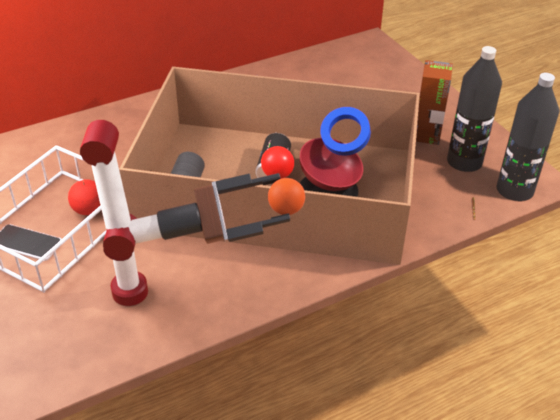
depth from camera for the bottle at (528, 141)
1.69 metres
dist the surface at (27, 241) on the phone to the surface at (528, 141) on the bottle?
1.11 metres
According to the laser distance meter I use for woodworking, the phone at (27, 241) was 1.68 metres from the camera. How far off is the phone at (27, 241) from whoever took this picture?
1.68 metres
